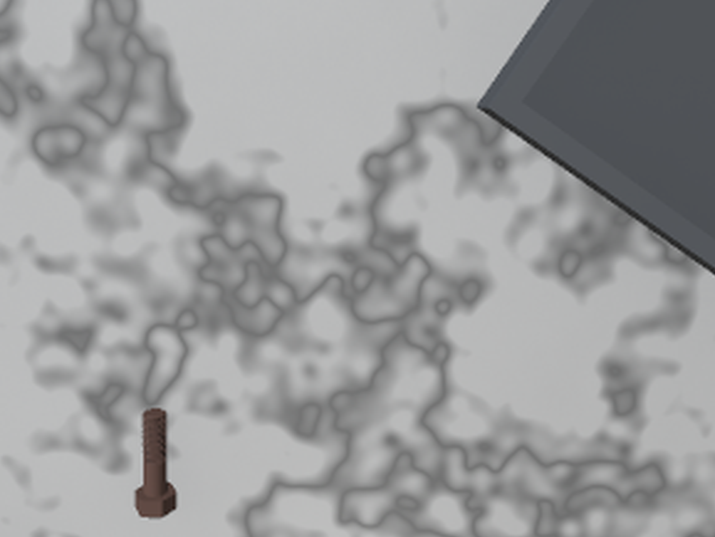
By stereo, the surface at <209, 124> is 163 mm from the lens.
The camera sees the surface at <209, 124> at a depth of 163 mm.
